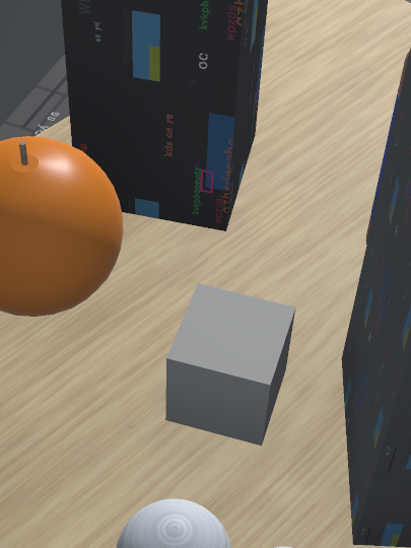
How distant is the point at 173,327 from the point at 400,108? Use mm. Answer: 153 millimetres.
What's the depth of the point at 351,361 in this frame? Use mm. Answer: 415 millimetres.
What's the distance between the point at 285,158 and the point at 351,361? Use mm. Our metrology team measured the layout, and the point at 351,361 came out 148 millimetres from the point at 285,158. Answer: 148 millimetres.
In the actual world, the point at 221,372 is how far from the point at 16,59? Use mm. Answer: 1531 millimetres.
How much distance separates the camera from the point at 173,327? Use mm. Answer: 454 millimetres.
